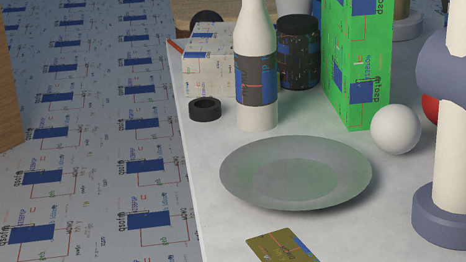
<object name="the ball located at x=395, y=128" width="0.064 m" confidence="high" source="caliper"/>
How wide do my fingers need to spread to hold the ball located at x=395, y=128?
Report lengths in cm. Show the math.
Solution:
Actual size ~ 6.4 cm (given)
No estimate is needed, so the answer is 6.4 cm.
